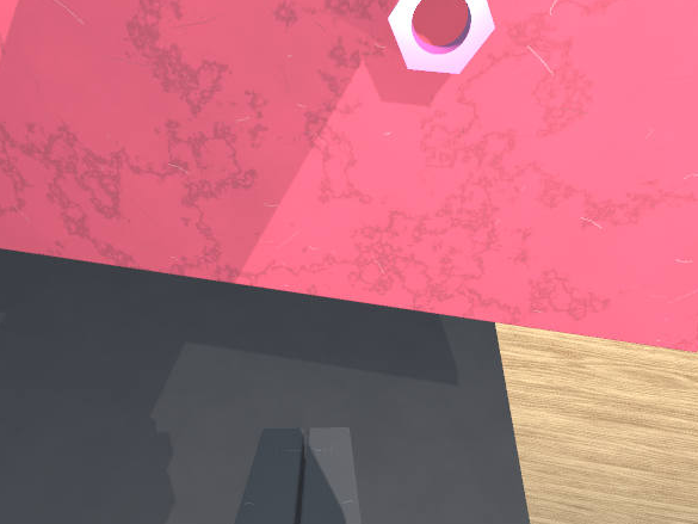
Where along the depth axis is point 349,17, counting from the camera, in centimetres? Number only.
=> 23.1
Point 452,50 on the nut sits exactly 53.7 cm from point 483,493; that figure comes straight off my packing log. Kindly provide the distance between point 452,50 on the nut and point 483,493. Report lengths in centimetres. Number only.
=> 53.7
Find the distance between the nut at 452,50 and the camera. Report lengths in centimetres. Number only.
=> 21.5
